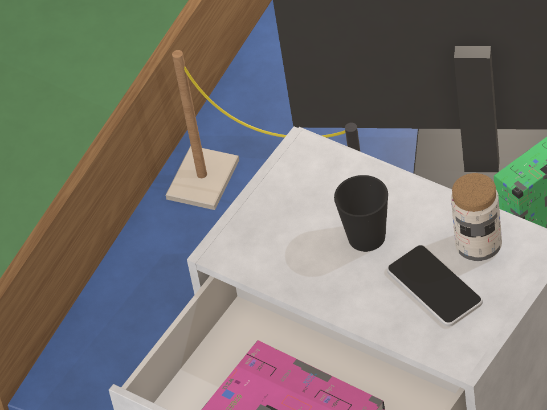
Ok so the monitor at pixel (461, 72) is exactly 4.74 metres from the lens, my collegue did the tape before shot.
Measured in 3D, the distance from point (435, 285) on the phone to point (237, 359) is 0.37 metres.
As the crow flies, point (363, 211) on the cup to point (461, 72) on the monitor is 0.4 metres.
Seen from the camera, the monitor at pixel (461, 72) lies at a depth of 4.74 metres.
